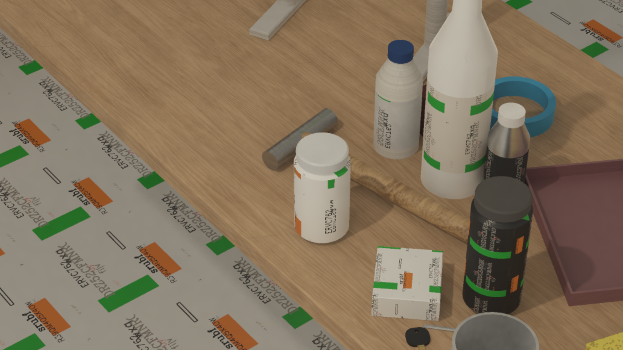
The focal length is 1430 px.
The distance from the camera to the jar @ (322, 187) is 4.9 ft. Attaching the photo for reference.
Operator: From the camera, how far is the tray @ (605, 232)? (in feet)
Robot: 5.1 ft
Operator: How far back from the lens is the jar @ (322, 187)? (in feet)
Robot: 4.9 ft
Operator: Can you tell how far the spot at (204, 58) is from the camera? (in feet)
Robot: 5.9 ft
